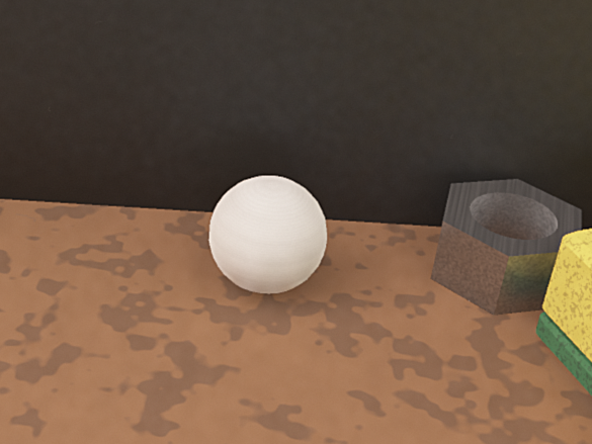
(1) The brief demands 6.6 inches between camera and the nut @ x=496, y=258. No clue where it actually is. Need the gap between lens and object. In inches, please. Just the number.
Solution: 9.5
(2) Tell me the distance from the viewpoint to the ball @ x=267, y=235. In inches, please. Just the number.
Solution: 9
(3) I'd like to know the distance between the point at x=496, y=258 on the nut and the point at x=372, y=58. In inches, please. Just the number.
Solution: 2.2
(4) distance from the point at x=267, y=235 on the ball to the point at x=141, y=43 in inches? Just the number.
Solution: 2.2
